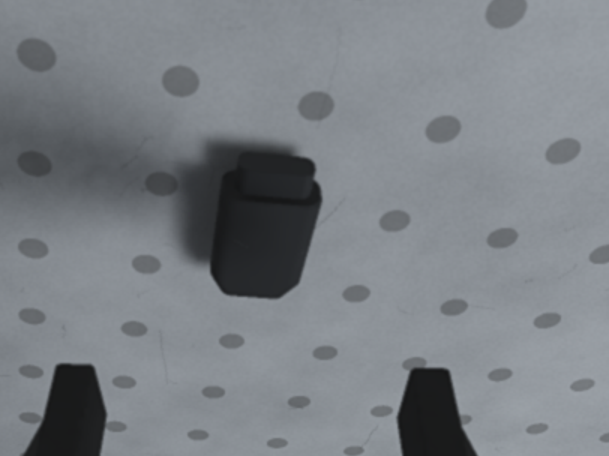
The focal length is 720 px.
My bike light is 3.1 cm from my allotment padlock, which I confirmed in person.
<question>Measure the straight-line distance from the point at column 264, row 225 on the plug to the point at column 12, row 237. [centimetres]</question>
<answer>6.4 cm</answer>
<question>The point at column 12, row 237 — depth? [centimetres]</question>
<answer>17.1 cm</answer>
